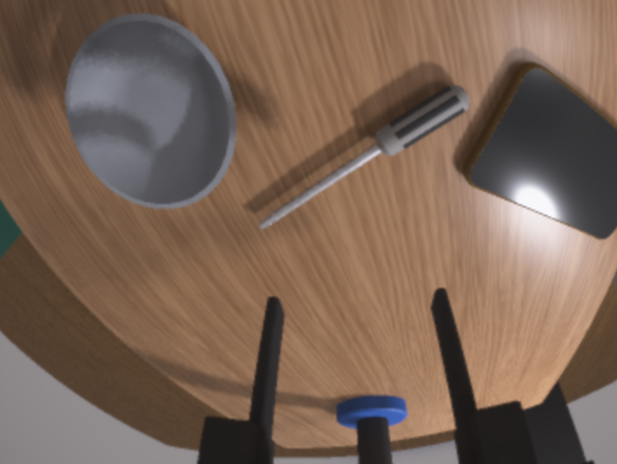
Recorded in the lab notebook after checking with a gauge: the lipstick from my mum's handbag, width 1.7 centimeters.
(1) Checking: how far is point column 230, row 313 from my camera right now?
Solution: 24.7 centimeters or so.
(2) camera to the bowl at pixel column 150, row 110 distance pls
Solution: Roughly 14.1 centimeters from the viewpoint.
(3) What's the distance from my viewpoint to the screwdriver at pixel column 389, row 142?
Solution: I'd estimate 13.4 centimeters.
